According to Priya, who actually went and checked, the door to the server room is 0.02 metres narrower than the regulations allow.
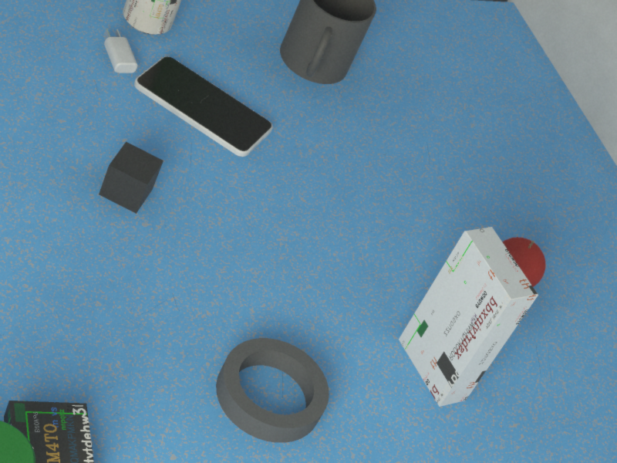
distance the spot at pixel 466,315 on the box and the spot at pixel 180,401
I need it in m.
0.29
